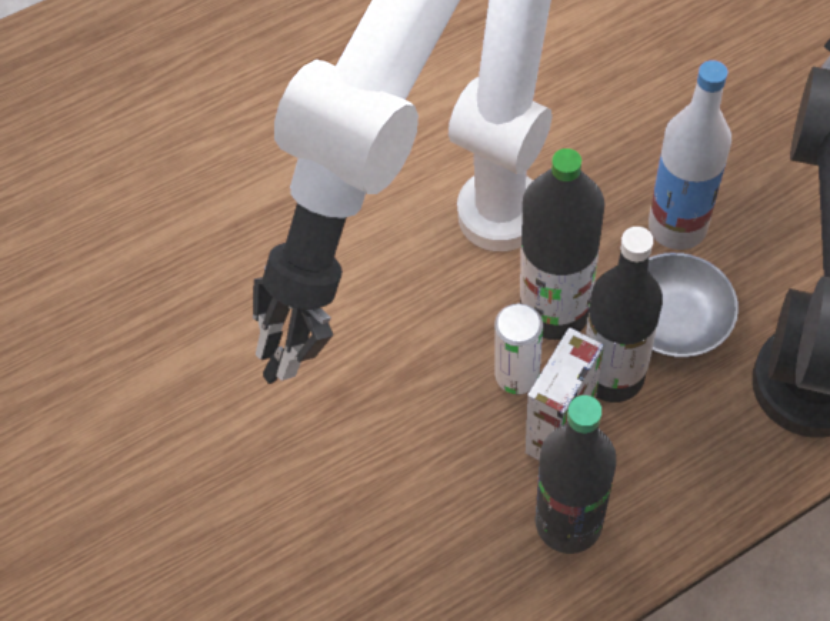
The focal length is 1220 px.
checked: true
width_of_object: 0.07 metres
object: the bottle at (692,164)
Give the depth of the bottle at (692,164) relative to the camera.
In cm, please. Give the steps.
Physical size: about 7.0 cm (from the question)
Edge pixels: (663, 147), (725, 162)
Size in pixels = sqrt((725 - 663)^2 + (162 - 147)^2) = 64 px
Distance from the camera = focal length * physical size / size in pixels = 1220 * 7.0 / 64 = 133.4 cm
